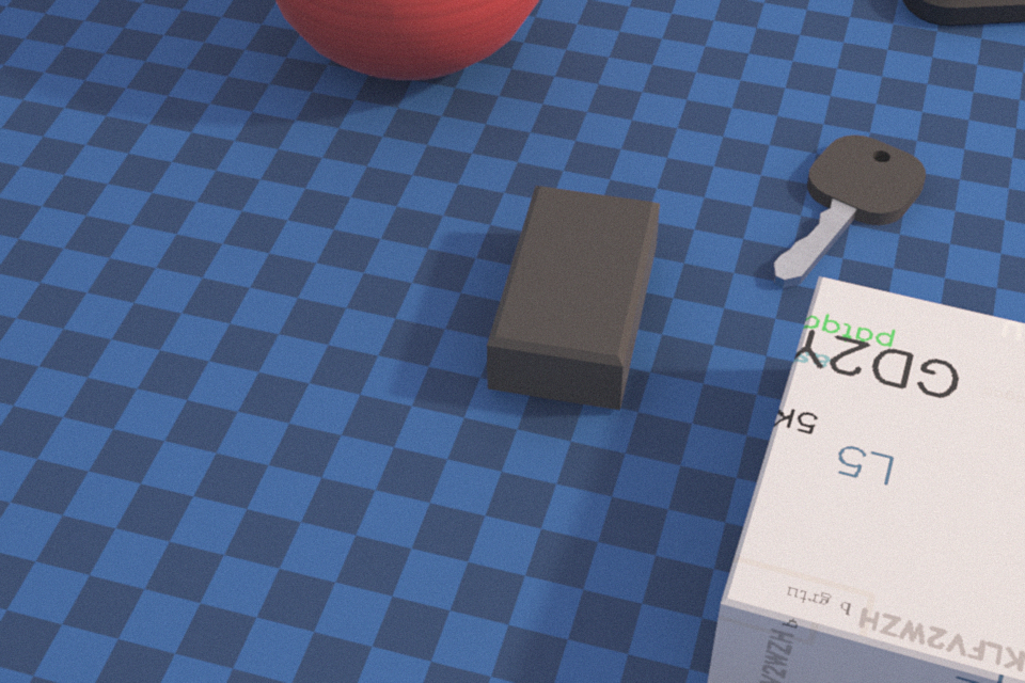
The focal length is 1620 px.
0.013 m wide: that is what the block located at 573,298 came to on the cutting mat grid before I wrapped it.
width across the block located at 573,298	0.013 m
